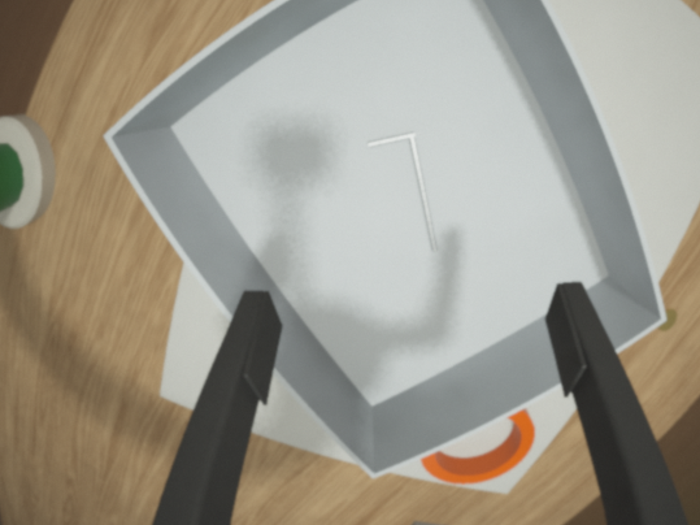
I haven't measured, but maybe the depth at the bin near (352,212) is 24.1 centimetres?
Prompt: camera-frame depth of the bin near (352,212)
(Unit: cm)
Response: I'd estimate 27.5 centimetres.

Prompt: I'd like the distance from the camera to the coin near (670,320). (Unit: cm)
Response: About 29.8 centimetres from the camera.

